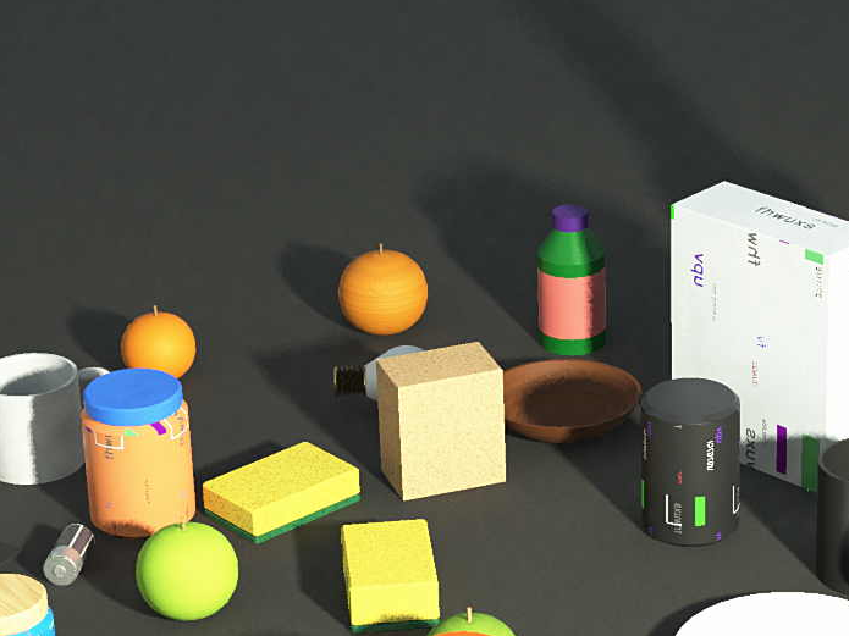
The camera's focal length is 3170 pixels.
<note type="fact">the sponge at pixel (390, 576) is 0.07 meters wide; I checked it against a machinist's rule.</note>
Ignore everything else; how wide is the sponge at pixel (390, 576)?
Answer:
0.07 meters
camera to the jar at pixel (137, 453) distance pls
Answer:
2.56 meters
